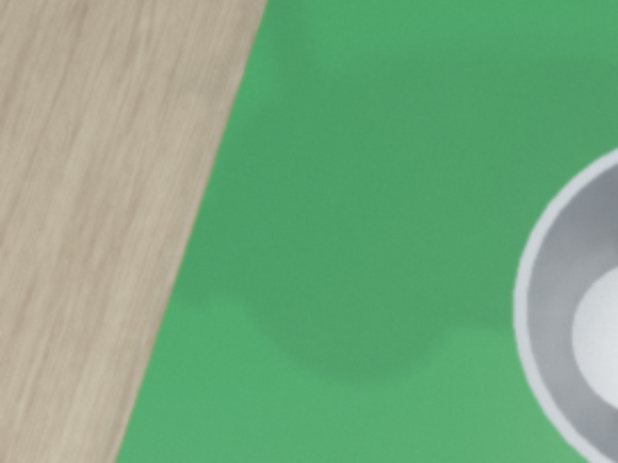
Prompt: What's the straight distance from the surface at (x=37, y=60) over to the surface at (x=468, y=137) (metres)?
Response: 0.985 m

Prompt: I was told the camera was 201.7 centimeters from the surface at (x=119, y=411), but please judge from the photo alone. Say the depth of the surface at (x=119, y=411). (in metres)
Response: 1.029 m

